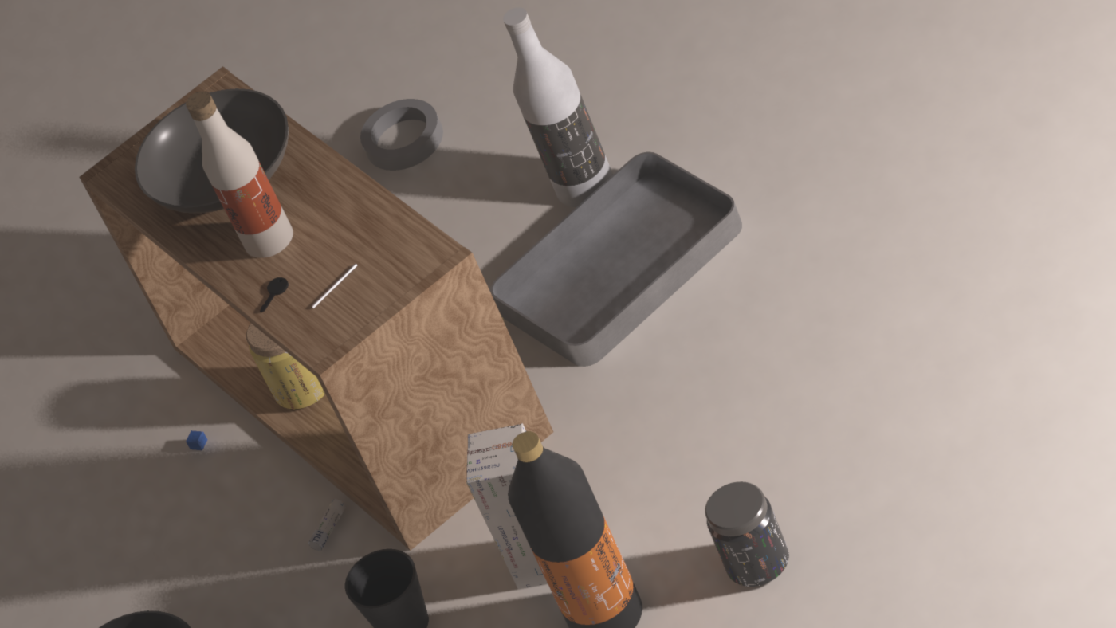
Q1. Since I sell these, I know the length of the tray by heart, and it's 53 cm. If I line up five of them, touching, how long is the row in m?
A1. 2.65

